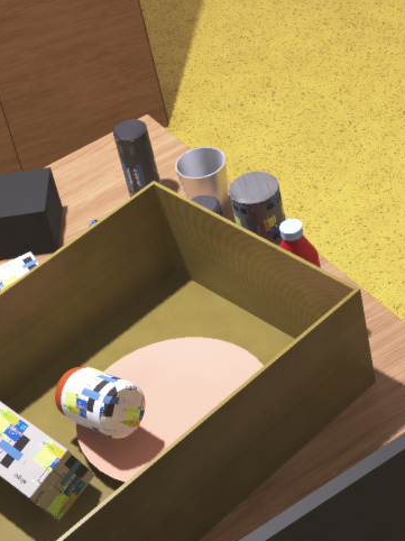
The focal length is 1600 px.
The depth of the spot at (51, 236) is 246 centimetres.
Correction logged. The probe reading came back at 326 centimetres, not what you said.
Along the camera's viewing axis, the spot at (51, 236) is 326 centimetres out.
